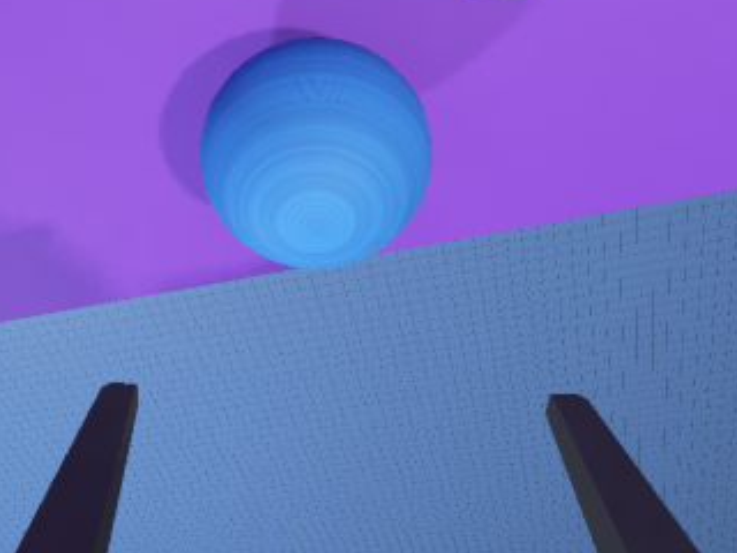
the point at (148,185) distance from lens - 0.229 m
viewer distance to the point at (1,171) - 0.222 m
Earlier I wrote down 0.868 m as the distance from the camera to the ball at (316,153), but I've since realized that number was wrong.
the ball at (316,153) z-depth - 0.164 m
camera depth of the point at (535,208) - 0.244 m
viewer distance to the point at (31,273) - 0.249 m
